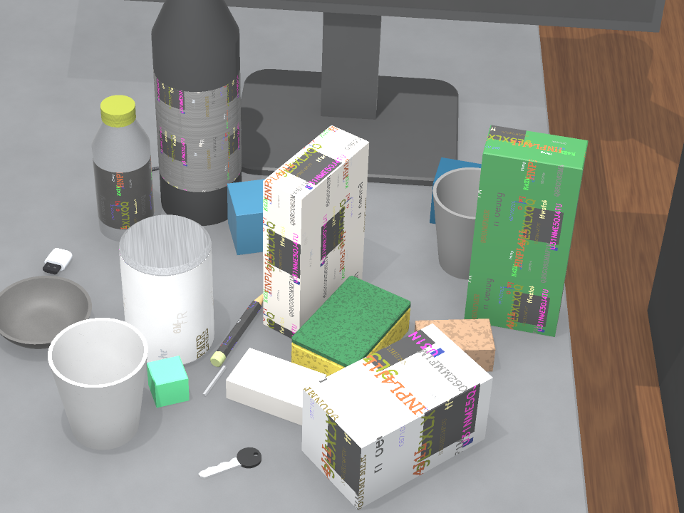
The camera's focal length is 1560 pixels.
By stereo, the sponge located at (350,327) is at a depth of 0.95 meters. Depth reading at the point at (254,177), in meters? Measured from the camera, the point at (254,177) is 1.1 meters away.
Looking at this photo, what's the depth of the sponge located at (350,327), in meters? The z-distance from the camera to the sponge located at (350,327) is 0.95 meters.
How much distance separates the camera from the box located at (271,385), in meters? The z-distance from the camera to the box located at (271,385) is 0.92 meters.
